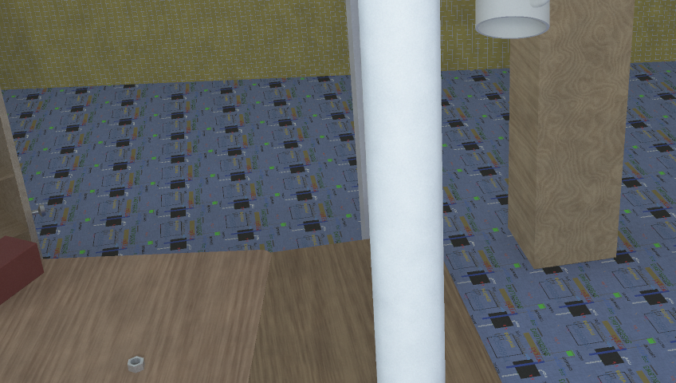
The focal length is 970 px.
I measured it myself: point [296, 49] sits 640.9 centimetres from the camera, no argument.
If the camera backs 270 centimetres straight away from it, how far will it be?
910.9 centimetres

